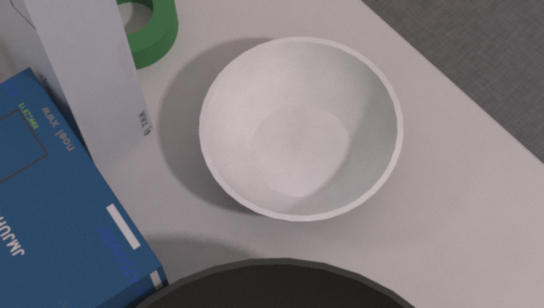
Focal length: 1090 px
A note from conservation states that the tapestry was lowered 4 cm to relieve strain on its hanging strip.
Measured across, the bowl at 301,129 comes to 10 cm.
